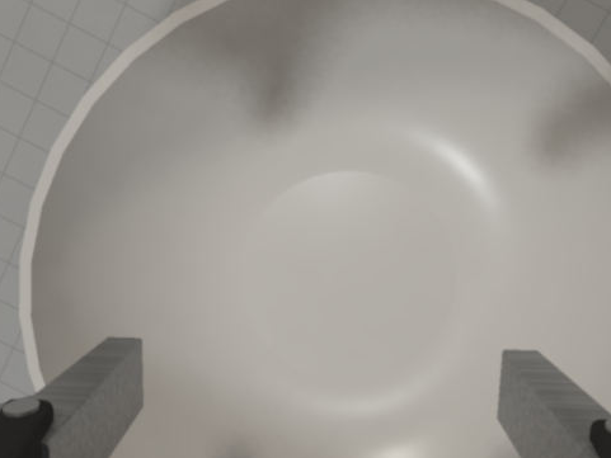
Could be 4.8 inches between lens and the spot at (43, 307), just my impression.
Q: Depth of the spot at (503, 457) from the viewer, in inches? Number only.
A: 7.2
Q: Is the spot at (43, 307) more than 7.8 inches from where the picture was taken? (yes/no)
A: no
